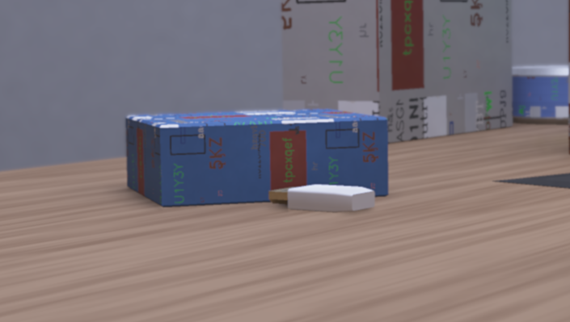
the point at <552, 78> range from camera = 91cm
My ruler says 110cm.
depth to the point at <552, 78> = 110cm
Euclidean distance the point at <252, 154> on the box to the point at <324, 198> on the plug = 4.9cm
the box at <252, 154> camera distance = 62.4cm
